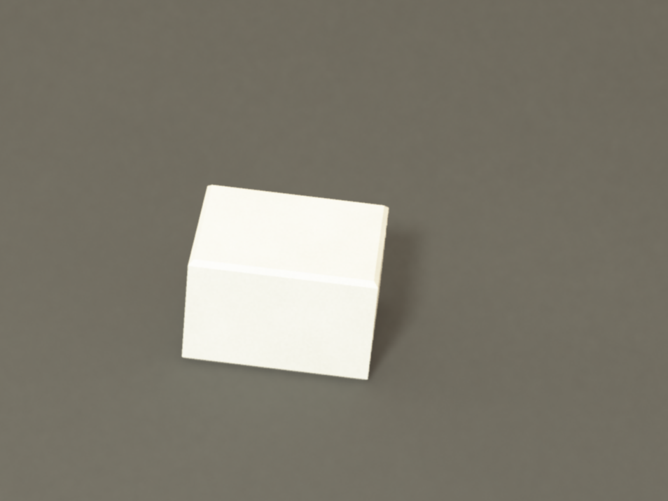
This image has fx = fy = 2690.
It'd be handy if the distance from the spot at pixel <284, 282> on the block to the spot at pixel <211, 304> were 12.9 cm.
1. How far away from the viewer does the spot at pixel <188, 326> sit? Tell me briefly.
It's 65.4 cm away.
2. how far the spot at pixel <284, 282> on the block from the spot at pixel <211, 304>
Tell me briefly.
Approximately 1.9 cm.
